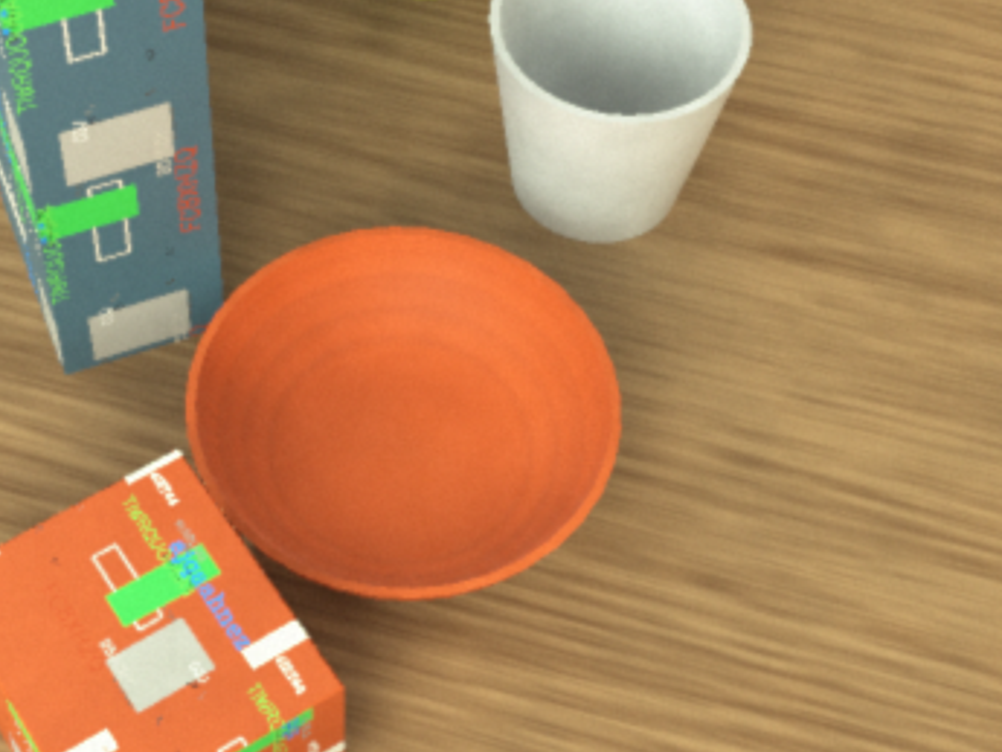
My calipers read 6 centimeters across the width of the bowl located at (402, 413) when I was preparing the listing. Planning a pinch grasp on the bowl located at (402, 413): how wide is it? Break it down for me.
Real span ≈ 6.0 cm (as stated)
No estimate is needed, so the answer is 6.0 cm.
